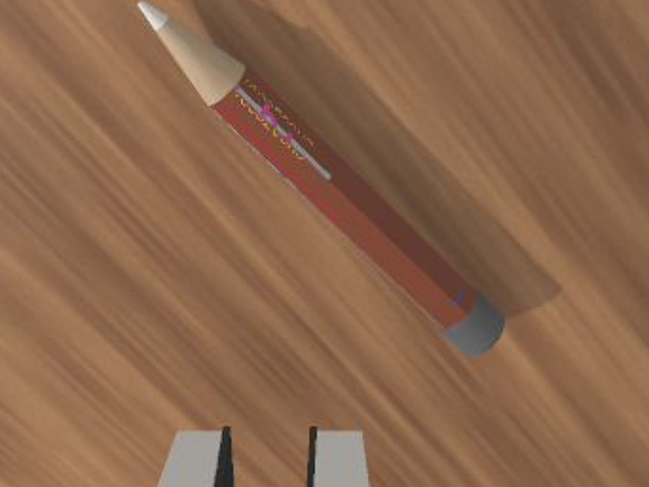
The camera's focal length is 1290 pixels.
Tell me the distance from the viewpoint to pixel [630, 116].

220mm.

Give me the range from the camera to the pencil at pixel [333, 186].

220mm.

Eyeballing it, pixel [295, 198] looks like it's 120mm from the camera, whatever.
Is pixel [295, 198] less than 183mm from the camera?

Nope.

